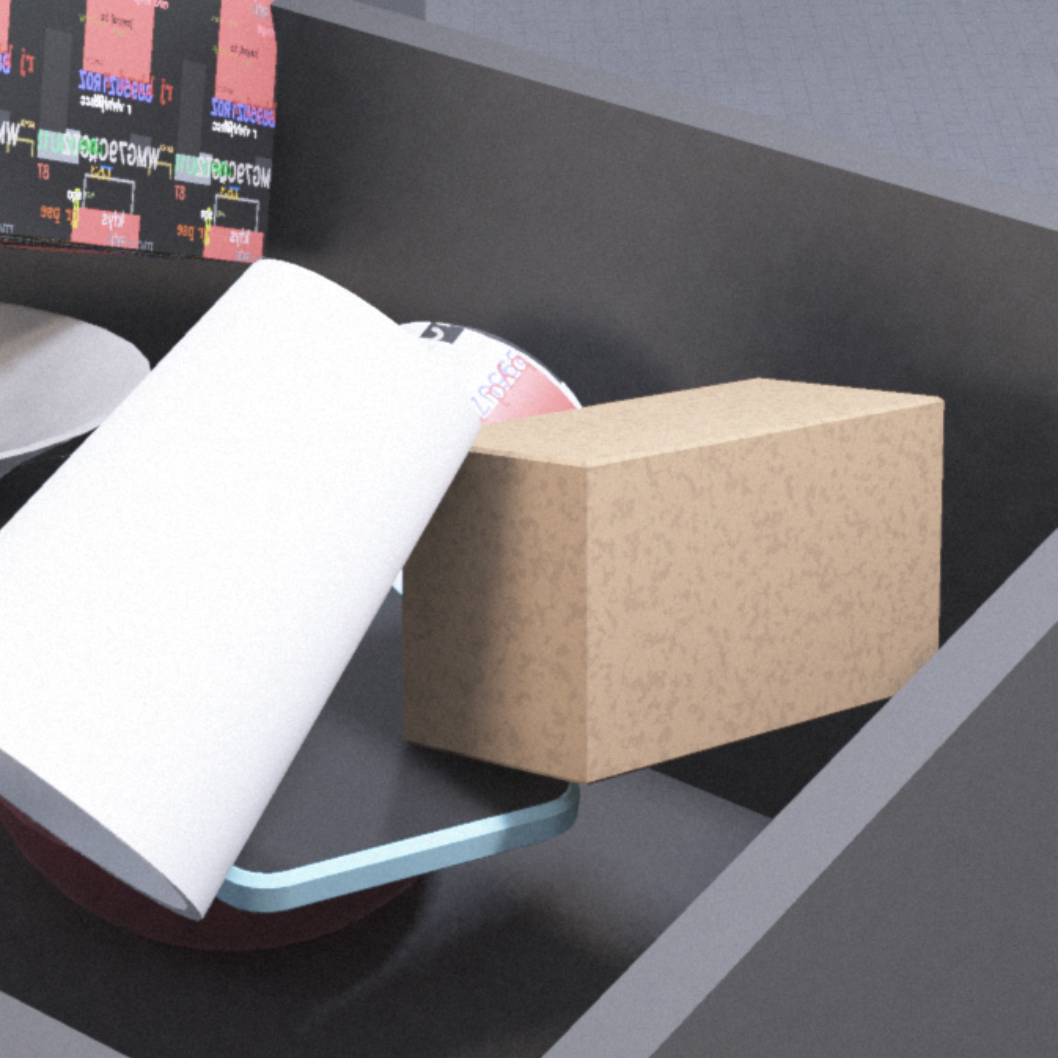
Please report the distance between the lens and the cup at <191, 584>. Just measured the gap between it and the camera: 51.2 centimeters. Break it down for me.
Depth = 51.2 cm (as stated)
So the depth is 51.2 cm.
